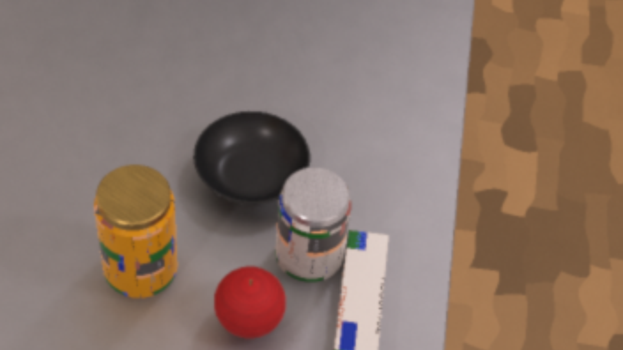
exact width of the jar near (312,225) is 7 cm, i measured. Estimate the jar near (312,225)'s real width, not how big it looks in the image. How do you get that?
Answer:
Physical size = 7.0 cm, as given
So the width is 7.0 cm.
